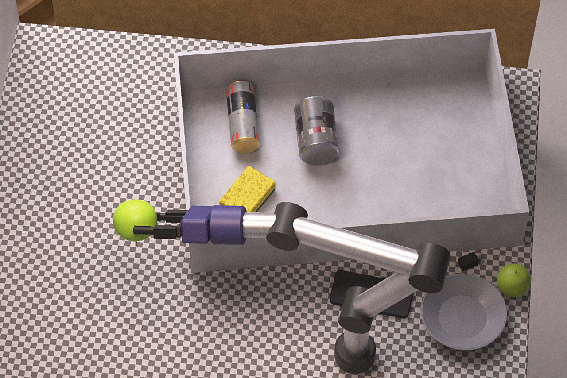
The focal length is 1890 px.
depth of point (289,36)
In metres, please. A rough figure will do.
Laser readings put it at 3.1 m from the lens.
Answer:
3.1
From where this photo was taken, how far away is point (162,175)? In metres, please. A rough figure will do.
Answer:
2.6
